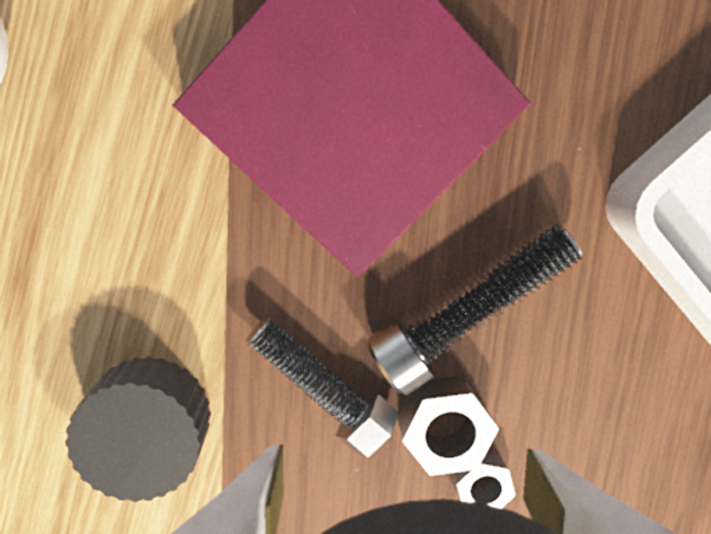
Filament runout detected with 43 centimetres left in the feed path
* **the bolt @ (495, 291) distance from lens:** 27 centimetres
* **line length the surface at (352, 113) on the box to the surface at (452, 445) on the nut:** 16 centimetres
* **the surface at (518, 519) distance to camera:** 9 centimetres
